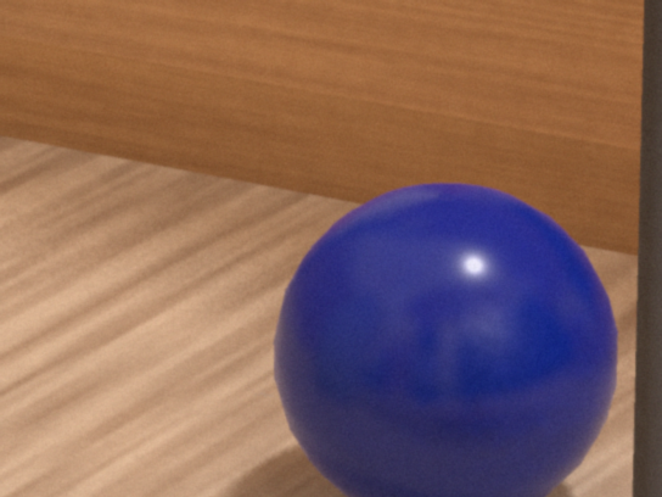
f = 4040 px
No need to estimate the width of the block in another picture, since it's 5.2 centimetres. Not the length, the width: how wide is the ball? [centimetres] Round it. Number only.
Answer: 4
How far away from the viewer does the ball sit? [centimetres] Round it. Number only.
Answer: 45
